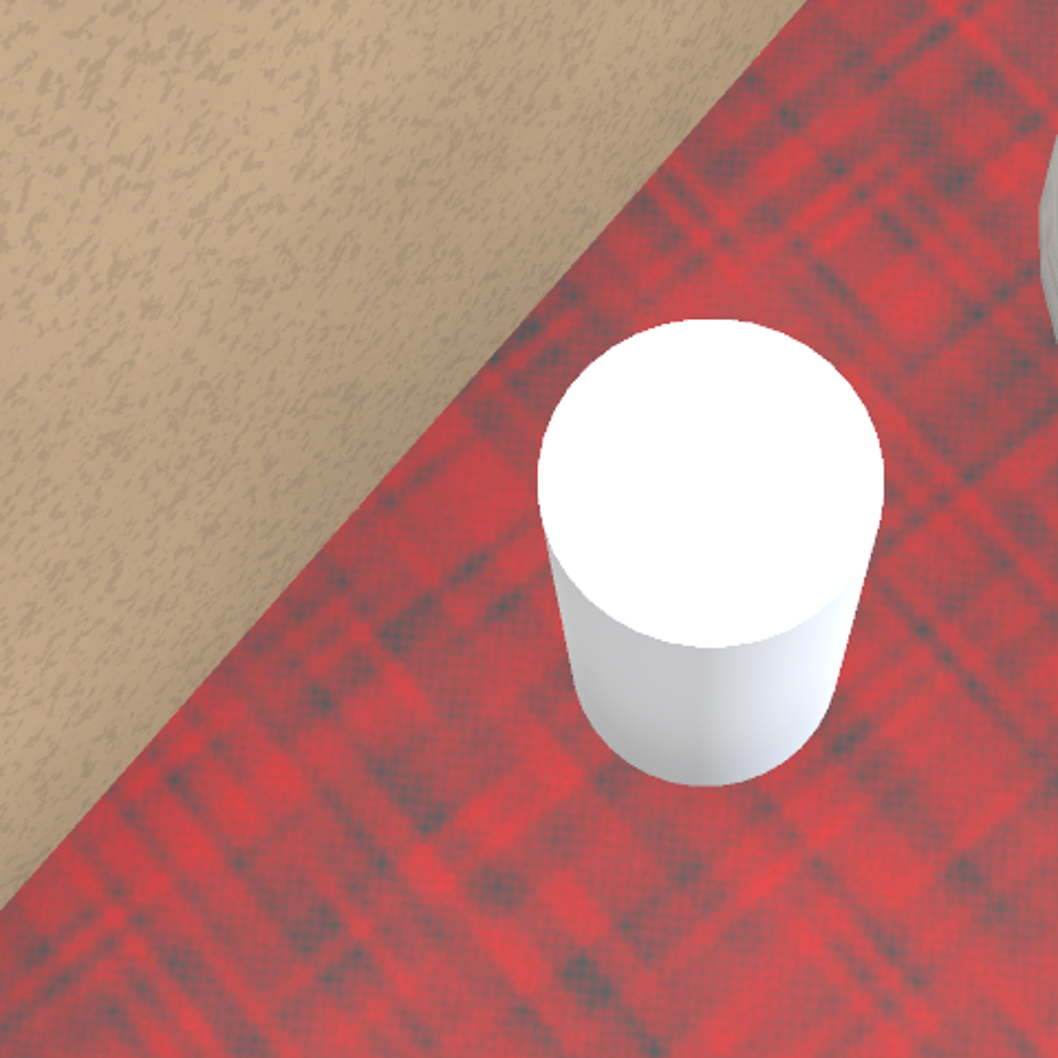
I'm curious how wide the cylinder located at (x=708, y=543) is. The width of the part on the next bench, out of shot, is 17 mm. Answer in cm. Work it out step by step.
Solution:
Distance: about 20.4 cm
Opposite edges: (556, 581), (878, 518)
Size in the image = sqrt((878 - 556)^2 + (581 - 518)^2) = 328 px
Focal length: about 2280 px
True size = distance * size in the image / focal length = 20.4 * 328 / 2280 = 2.9 cm
